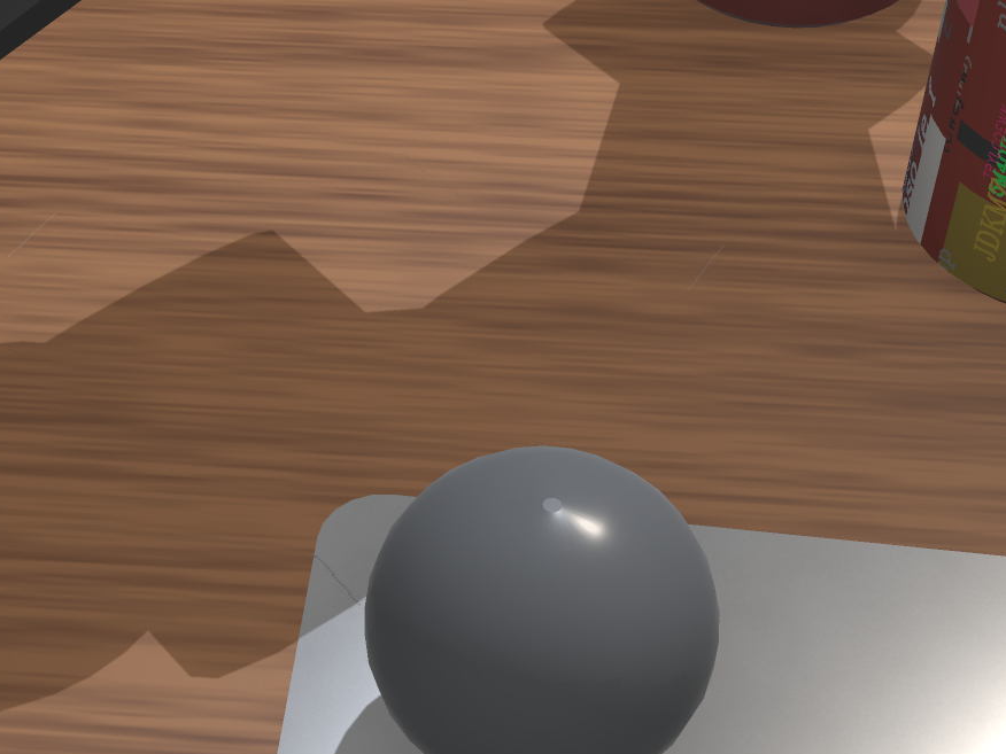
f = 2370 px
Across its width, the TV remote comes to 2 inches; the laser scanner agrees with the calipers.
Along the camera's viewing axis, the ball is 16.4 inches out.
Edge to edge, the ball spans 2.5 inches.
